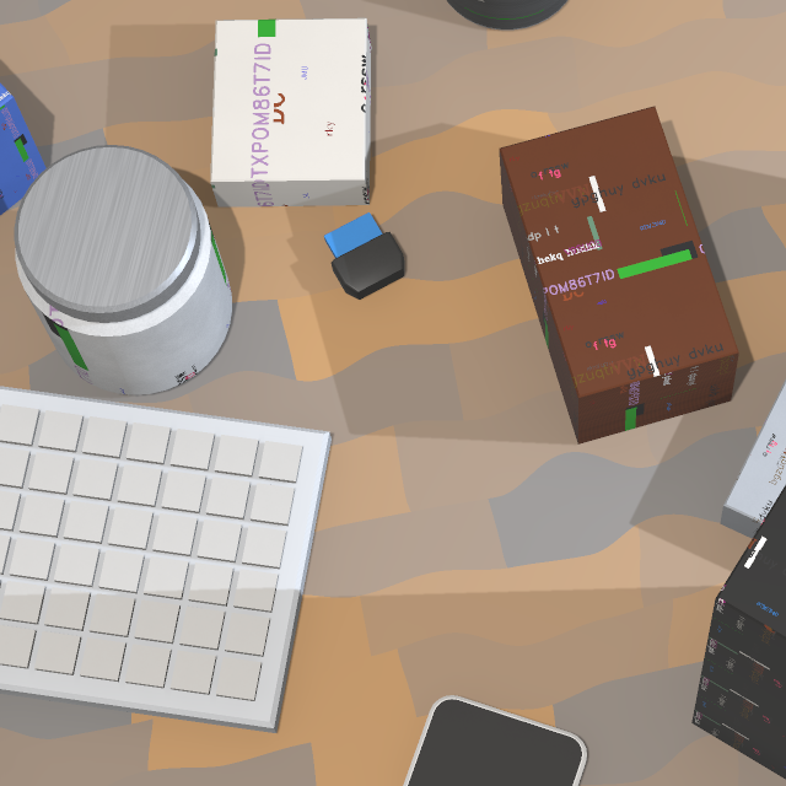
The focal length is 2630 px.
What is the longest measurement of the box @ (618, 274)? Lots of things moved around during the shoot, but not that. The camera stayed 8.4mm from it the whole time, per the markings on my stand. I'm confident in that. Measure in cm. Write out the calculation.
8.4mm can't be right, so I'll go by the picture.
Distance ≈ 112.2 cm
Edge pixels: (573, 128), (665, 419)
Apparent span = √((665 - 573)² + (419 - 128)²) = 305 px
True span = distance · apparent span / focal length = 112.2 · 305 / 2630 = 13.0 cm
